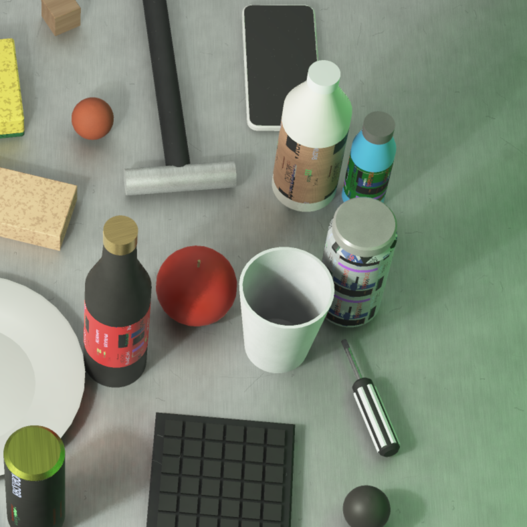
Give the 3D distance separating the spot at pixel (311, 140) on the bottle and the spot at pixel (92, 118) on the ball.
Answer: Around 24 cm, point to point.
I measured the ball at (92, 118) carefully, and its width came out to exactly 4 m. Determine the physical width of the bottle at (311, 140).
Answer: roughly 6 cm
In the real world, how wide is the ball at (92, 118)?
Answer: 4 m can't be right. It looks like about 4 cm.
